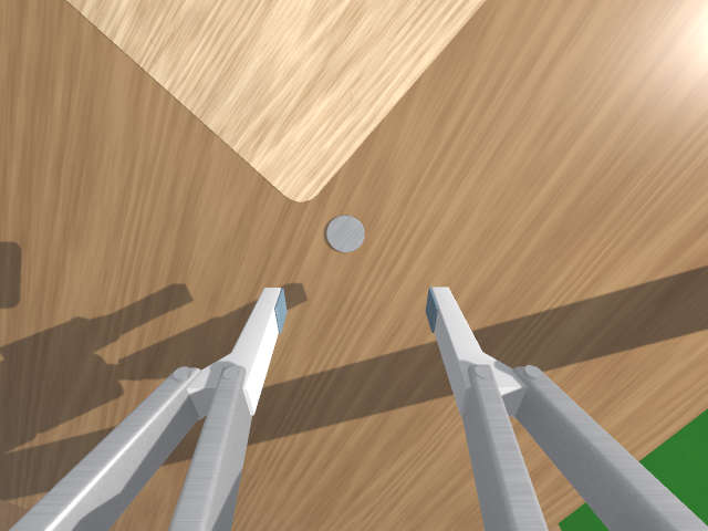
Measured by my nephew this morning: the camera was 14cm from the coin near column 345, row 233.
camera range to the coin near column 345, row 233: 14cm
